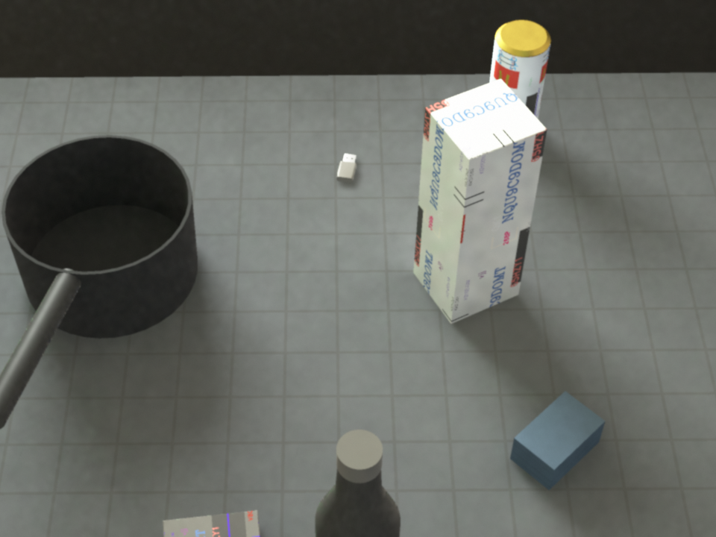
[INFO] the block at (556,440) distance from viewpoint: 107 cm.
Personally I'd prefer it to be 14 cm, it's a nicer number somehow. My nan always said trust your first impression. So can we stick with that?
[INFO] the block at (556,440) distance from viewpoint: 107 cm.
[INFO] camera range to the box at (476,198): 106 cm.
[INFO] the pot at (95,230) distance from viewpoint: 125 cm.
